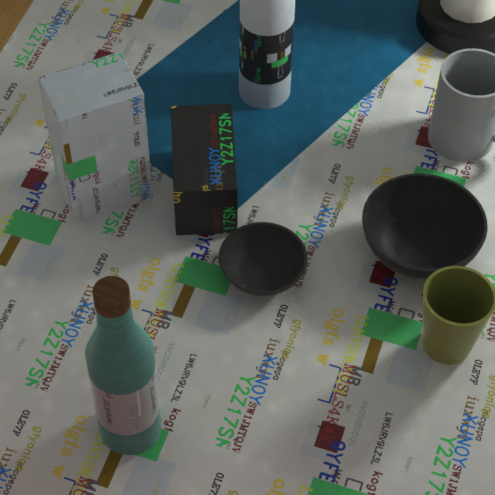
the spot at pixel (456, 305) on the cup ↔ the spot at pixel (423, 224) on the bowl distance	12.7 centimetres
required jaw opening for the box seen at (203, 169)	6.5 centimetres
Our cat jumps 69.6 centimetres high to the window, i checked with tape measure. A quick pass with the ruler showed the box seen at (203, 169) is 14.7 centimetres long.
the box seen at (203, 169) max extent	14.7 centimetres
